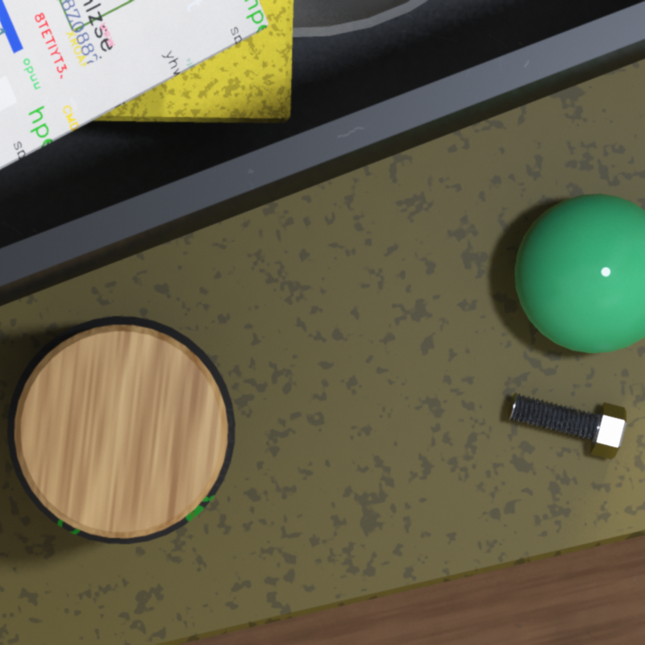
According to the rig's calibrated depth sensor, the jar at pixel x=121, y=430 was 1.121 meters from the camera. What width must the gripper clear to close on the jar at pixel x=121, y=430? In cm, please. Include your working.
Distance from the camera ≈ 112.1 cm (as stated)
Opposite edges: (7, 430), (235, 430)
Span in pixels = 235 - 7 = 228 px
Focal length ≈ 3600 px
Real span = distance from the camera * span in pixels / focal length = 112.1 * 228 / 3600 = 7.1 cm
